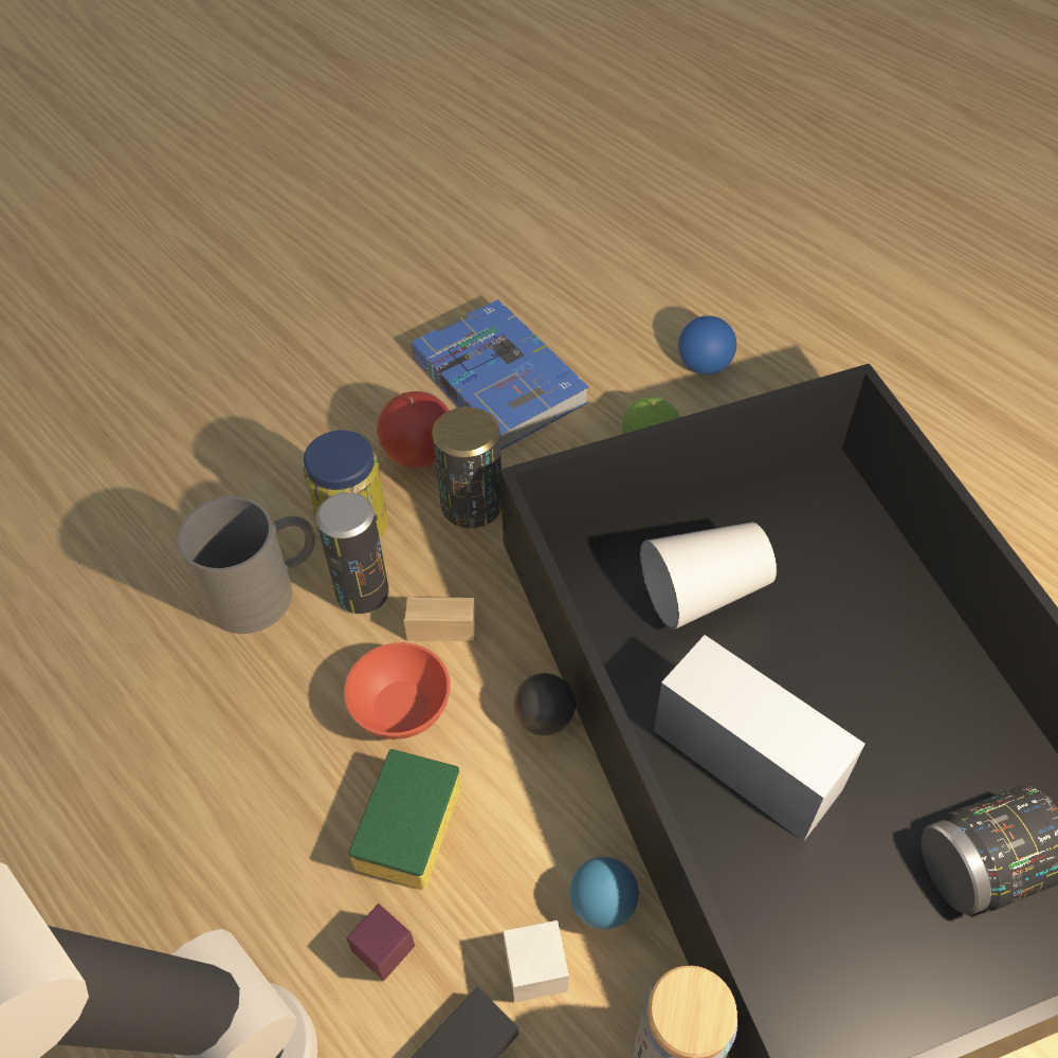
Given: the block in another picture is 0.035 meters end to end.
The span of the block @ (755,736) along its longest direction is 0.168 meters.
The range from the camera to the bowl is 1.086 meters.
